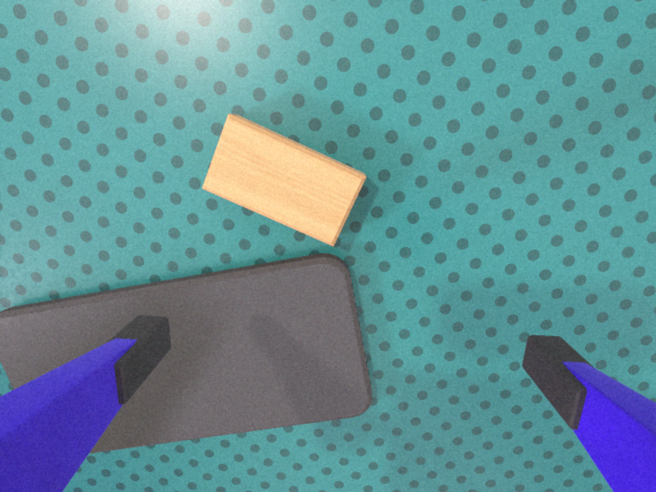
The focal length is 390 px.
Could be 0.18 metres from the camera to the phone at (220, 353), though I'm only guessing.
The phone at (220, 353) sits 0.158 metres from the camera.
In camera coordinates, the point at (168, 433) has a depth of 0.171 metres.
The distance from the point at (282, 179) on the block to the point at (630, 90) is 0.124 metres.
